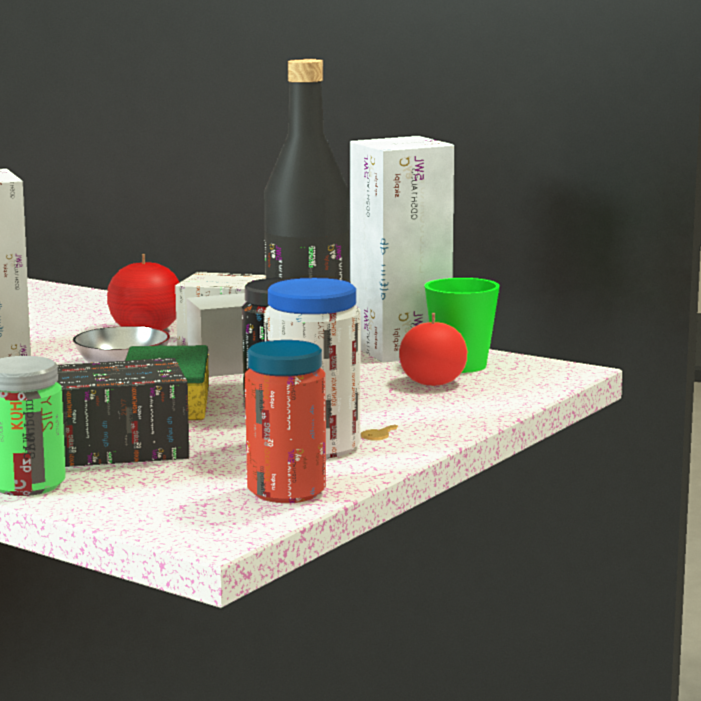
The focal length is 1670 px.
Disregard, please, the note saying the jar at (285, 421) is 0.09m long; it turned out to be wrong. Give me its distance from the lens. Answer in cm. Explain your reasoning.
Real size ~ 12.0 cm
Edges: (285, 340), (285, 502)
Size in pixels = 502 - 340 = 162 px
Distance from the camera = focal length * real size / size in pixels = 1670 * 12.0 / 162 = 123.7 cm
